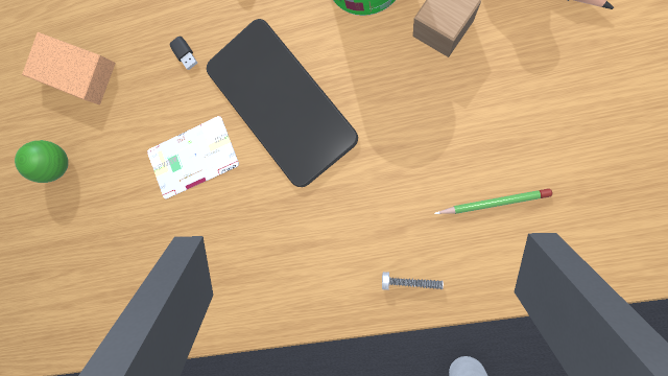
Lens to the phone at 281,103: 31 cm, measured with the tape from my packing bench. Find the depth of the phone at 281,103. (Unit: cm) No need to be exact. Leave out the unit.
31
